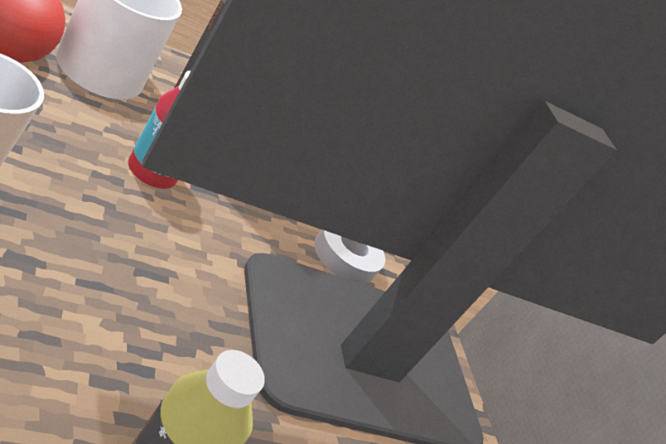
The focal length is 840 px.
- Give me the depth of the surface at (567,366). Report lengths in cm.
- 119 centimeters
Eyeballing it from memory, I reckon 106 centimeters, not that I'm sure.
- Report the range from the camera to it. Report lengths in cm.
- 119 centimeters
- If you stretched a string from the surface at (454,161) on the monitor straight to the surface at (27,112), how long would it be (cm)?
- 31 centimeters
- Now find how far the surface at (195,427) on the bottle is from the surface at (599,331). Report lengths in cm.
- 82 centimeters
